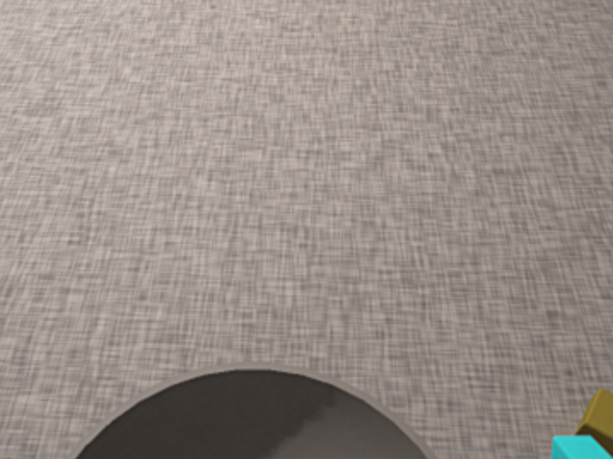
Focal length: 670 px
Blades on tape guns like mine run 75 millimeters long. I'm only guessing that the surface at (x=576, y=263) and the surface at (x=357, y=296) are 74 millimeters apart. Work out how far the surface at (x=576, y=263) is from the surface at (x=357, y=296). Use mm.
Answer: 105
